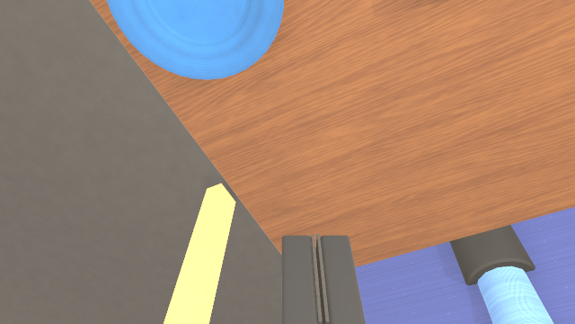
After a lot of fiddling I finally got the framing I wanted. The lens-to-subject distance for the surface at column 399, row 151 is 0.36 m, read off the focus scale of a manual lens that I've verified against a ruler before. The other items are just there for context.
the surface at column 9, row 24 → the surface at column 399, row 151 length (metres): 1.226
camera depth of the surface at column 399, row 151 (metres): 0.36
